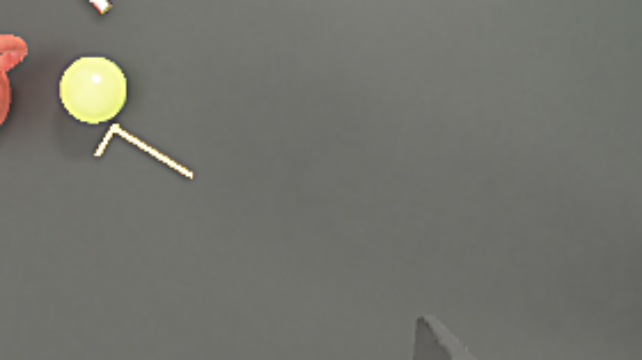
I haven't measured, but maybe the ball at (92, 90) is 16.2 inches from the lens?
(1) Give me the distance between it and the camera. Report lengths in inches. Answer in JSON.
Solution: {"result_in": 14.7}
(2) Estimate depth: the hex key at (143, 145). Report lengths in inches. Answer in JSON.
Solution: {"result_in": 16.4}
